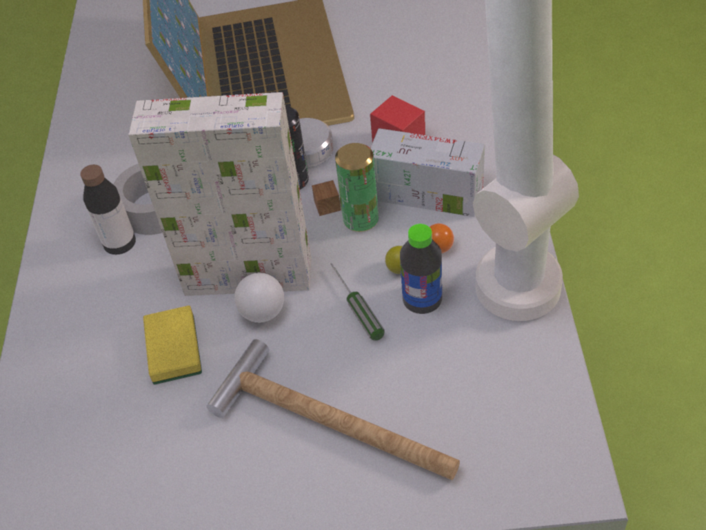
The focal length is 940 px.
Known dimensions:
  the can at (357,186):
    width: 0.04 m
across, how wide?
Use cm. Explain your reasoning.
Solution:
Real size = 4.0 cm, as given
There's nothing to calculate: the width is 4.0 cm.
